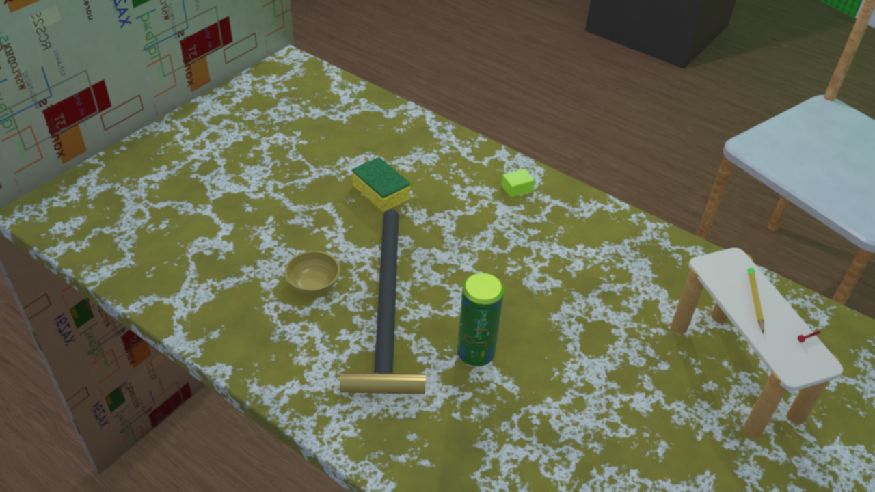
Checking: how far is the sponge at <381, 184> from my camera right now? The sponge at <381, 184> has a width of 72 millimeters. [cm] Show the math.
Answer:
Actual span ≈ 7.2 cm (your figure)
Endpoints: (367, 198), (393, 169)
Span in the image = √((393 − 367)² + (198 − 169)²) = 39 px
Focal length ≈ 840 px
Depth = focal length × actual span / span in the image = 840 × 7.2 / 39 = 155.1 cm
